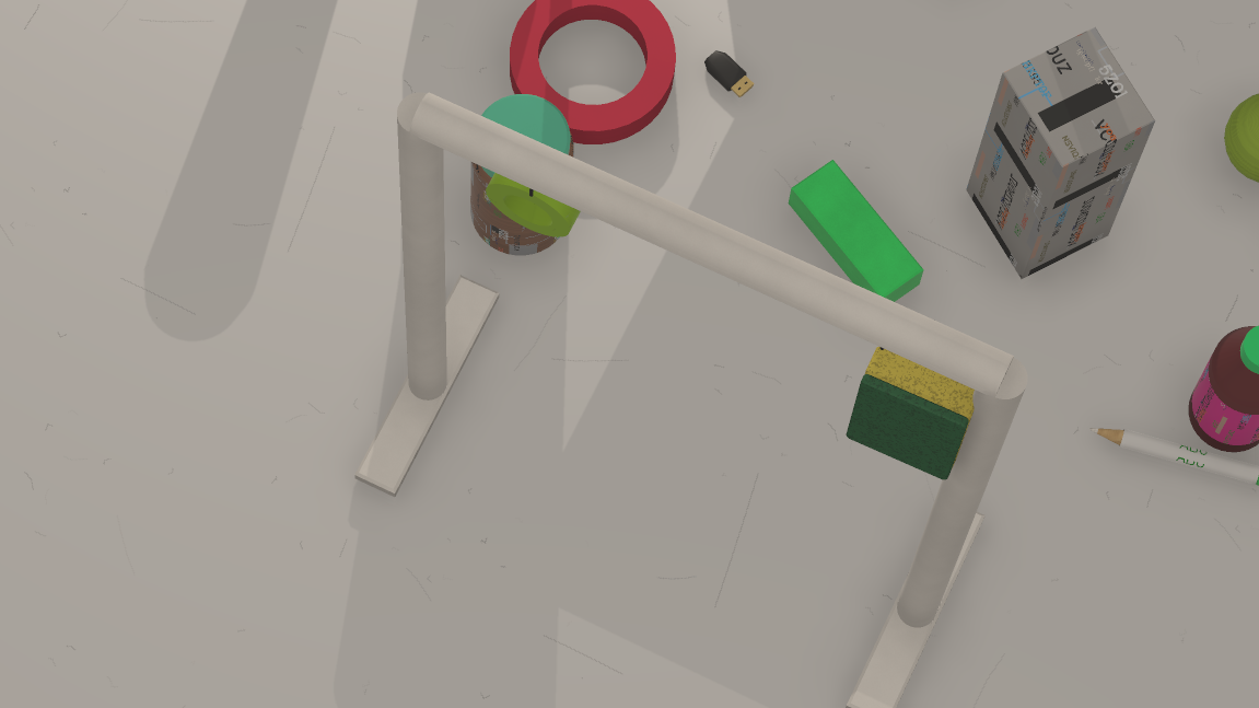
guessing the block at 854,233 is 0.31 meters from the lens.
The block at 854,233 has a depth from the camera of 2.68 meters.
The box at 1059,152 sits 2.52 meters from the camera.
